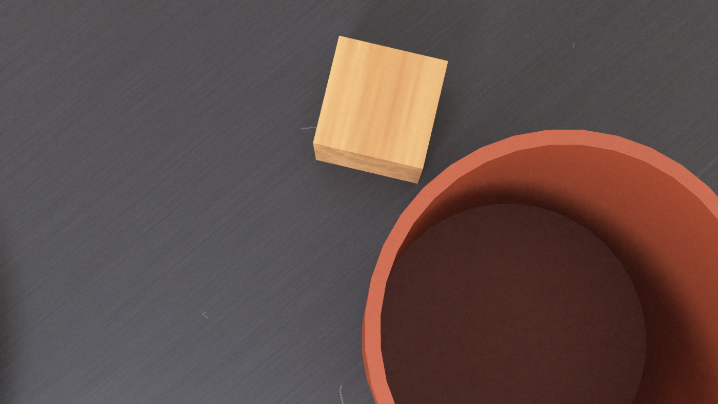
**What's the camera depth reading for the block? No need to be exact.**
34 cm

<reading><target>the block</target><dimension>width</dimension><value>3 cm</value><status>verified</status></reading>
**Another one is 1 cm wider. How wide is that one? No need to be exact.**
4 cm

